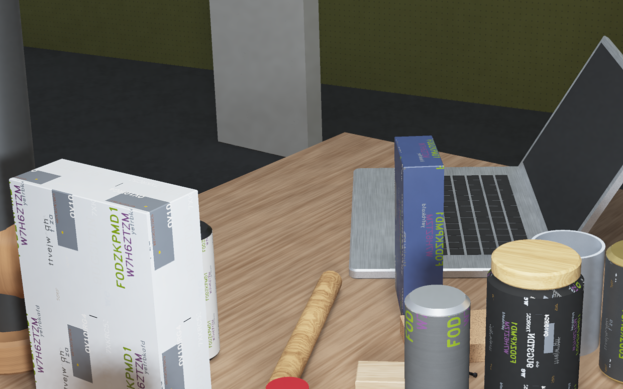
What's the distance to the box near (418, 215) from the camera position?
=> Approximately 1126 millimeters
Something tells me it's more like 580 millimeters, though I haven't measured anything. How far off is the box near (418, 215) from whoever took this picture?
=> Approximately 1126 millimeters
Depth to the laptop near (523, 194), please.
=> Approximately 1481 millimeters
